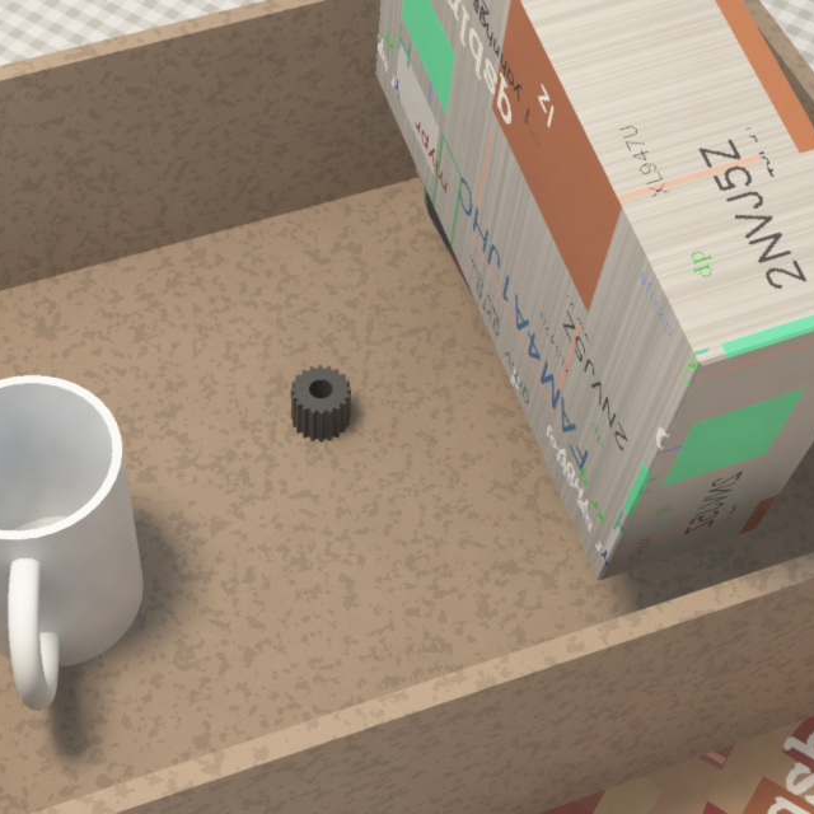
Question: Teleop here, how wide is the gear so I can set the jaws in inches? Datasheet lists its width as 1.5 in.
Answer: 1.5

